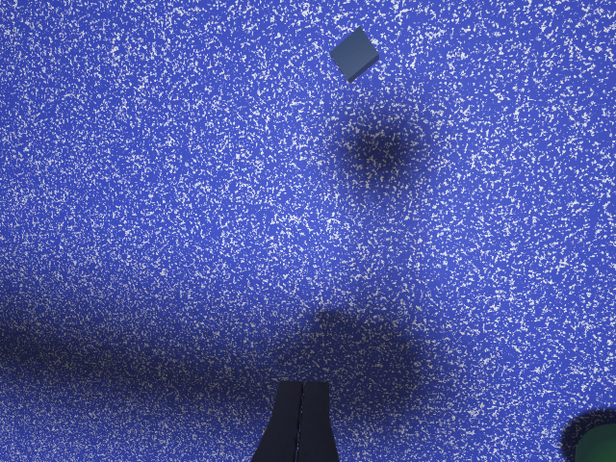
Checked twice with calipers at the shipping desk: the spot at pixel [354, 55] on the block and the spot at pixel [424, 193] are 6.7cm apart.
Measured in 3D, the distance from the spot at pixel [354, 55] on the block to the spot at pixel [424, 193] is 6.7cm.
